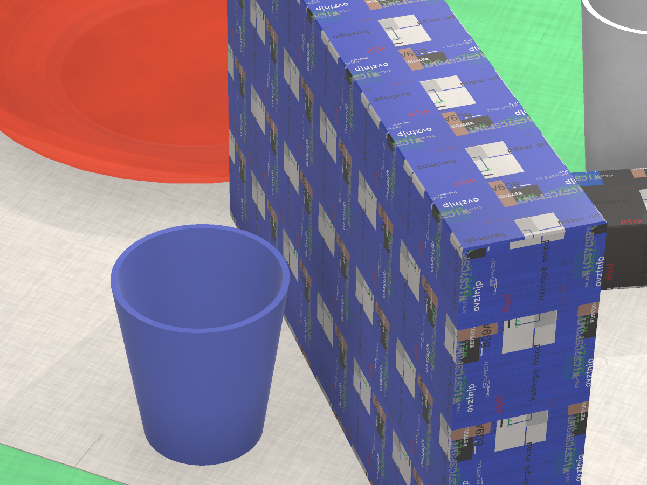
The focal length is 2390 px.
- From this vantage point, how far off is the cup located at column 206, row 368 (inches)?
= 40.6
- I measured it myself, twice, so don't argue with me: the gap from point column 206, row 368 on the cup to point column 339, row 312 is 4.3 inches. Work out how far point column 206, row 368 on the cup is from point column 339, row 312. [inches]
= 4.3
